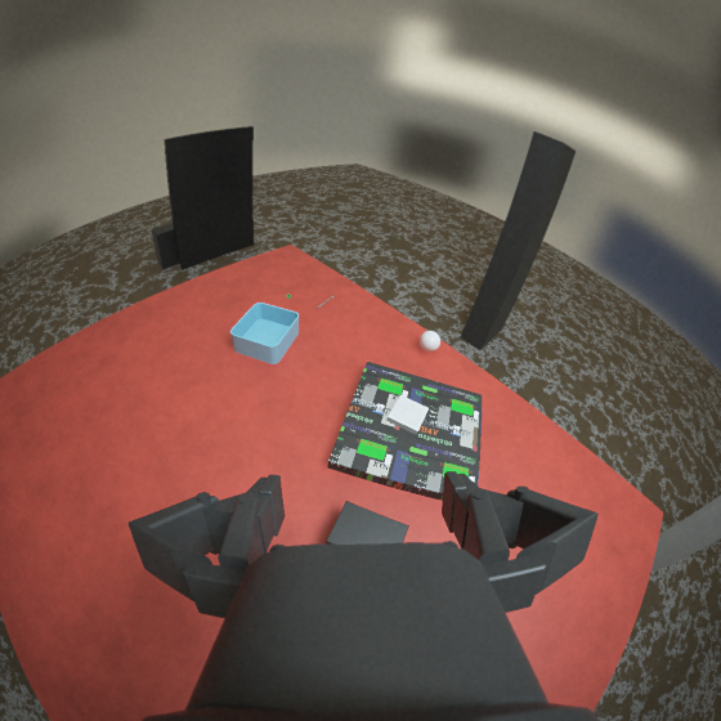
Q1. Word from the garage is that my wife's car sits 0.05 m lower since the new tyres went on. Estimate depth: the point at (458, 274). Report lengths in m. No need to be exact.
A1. about 2.65 m

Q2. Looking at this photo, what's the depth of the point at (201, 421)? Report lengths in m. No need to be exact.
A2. about 0.44 m

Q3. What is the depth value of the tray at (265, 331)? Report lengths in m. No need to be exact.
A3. about 0.6 m

